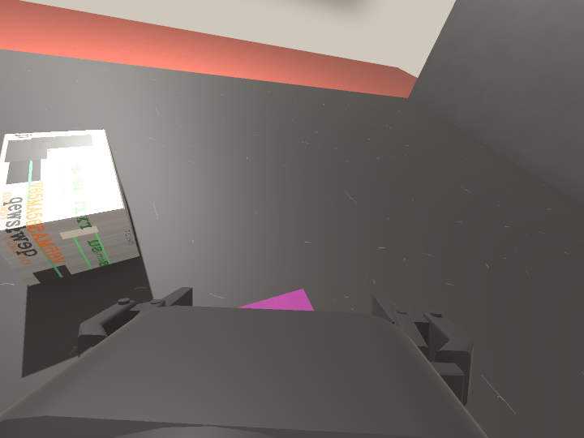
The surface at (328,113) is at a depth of 53.9cm.
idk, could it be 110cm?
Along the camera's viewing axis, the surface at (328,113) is 53.9cm out.
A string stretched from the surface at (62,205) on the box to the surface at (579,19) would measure 79.2cm.
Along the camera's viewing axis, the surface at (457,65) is 65cm out.
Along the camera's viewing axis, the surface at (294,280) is 21.9cm out.
